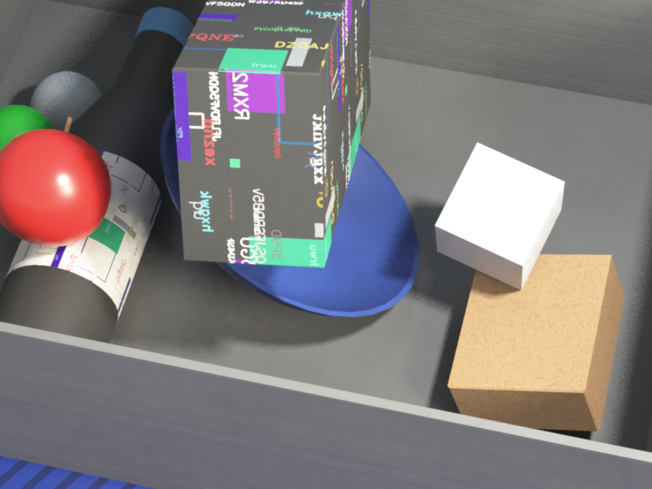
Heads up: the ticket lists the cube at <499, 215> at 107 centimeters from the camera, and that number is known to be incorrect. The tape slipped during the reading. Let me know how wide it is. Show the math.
Depth ≈ 94.2 cm
Endpoints: (451, 193), (547, 238)
Apparent size = √((547 − 451)² + (238 − 193)²) = 106 px
Focal length ≈ 1940 px
True size = depth × apparent size / focal length = 94.2 × 106 / 1940 = 5.1 cm
